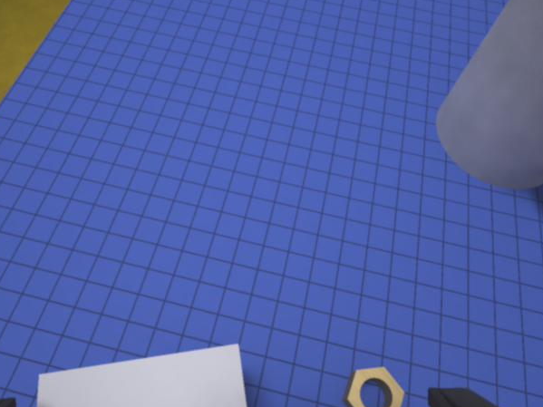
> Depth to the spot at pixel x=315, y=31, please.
271 millimetres
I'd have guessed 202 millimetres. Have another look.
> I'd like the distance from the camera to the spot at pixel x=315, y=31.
271 millimetres
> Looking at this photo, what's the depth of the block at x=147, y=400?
118 millimetres
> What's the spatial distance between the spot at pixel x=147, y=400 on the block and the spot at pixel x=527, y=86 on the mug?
181 millimetres
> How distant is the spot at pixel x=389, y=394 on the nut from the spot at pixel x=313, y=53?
190 millimetres
